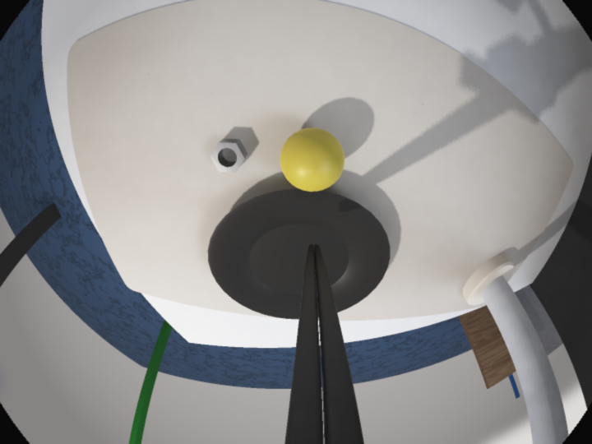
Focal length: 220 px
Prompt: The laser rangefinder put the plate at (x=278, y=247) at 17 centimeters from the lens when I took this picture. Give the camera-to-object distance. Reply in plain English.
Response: 17 centimeters from the camera.

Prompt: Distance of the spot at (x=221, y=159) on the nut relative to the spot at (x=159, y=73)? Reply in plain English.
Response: It comes to 7.5 centimeters.

